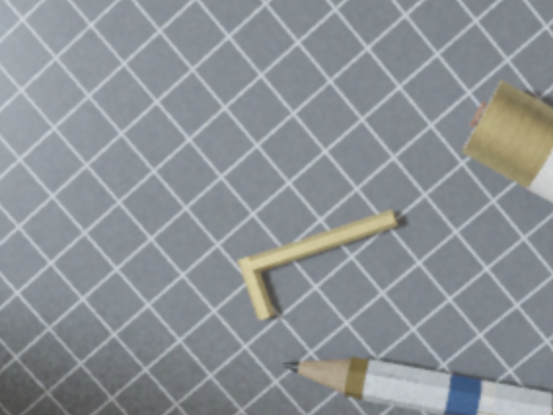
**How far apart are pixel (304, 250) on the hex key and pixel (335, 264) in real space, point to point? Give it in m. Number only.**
0.009

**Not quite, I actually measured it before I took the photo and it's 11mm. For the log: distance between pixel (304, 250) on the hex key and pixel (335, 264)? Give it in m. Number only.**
0.011

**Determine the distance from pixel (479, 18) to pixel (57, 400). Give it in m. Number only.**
0.177

